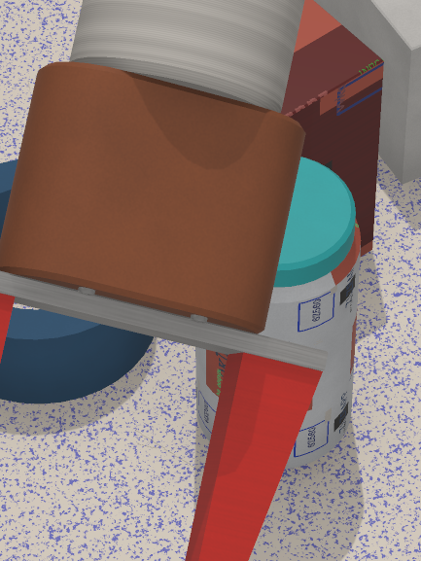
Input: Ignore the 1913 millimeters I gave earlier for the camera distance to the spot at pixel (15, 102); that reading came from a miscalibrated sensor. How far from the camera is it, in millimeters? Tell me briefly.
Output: Looks like 1480 millimeters.
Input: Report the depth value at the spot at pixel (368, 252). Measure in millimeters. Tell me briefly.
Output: The depth is 1414 millimeters.
